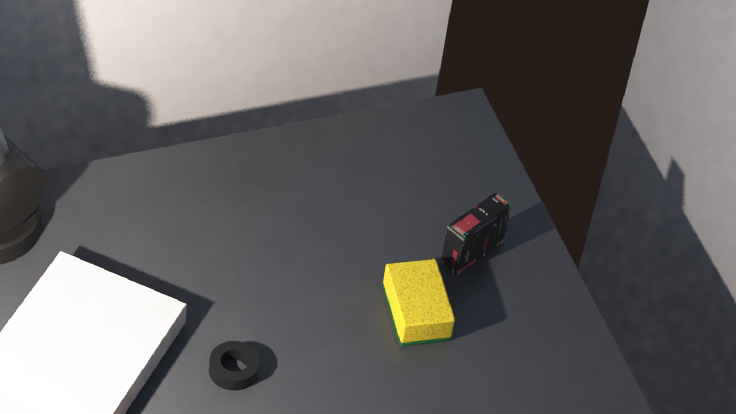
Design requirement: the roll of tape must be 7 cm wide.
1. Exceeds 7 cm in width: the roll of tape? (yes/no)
No
